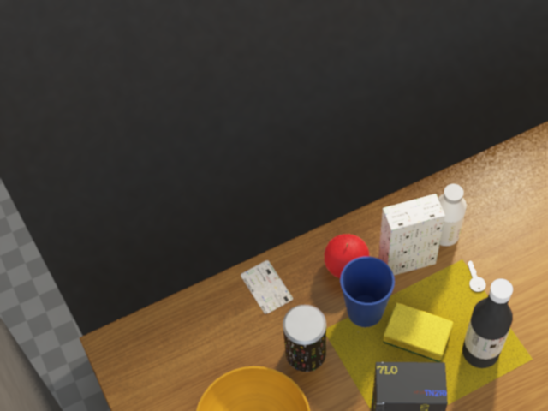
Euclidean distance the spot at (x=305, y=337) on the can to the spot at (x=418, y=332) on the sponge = 0.21 m
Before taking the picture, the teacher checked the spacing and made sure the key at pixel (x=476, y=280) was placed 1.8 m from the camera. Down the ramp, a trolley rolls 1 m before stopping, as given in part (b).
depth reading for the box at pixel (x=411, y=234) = 1.7 m
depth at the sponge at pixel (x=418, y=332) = 1.72 m
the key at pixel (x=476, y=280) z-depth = 1.8 m
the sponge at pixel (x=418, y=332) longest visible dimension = 0.1 m
